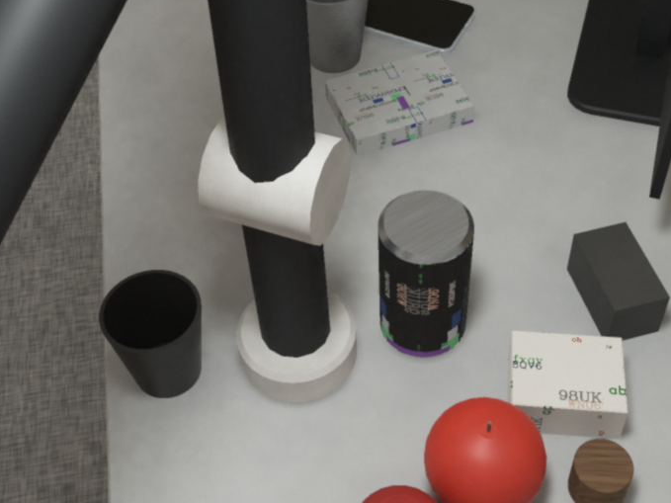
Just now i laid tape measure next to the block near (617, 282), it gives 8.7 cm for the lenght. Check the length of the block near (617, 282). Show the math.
Actual size = 8.7 cm (as stated)
Answer: 8.7 cm
